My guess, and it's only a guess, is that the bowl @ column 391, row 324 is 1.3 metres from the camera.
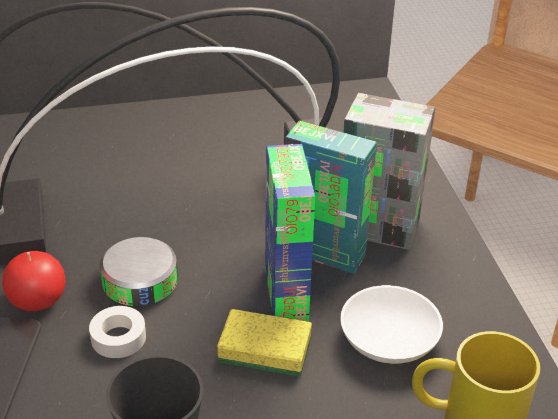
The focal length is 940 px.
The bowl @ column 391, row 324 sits 1.021 metres from the camera.
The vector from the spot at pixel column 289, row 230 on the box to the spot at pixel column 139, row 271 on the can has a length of 0.194 metres.
